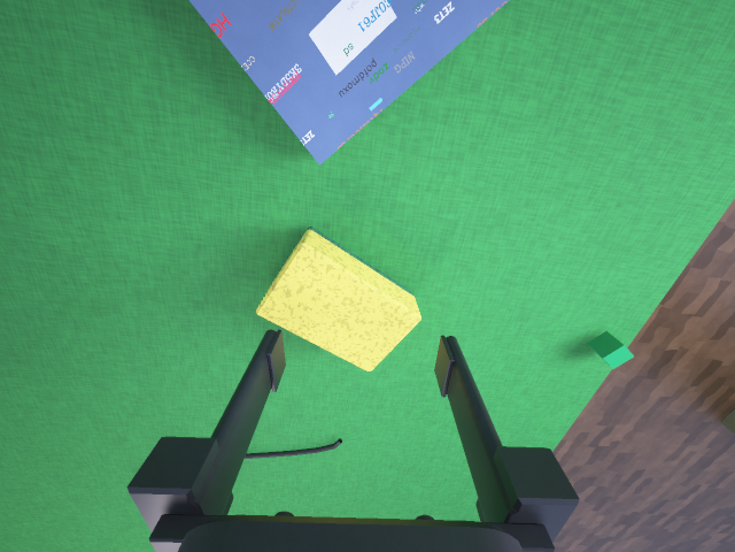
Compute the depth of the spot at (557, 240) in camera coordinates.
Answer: roughly 219 mm
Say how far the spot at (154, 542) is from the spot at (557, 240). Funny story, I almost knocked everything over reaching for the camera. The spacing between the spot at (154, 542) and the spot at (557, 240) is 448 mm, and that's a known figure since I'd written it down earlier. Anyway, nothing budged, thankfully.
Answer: 448 mm
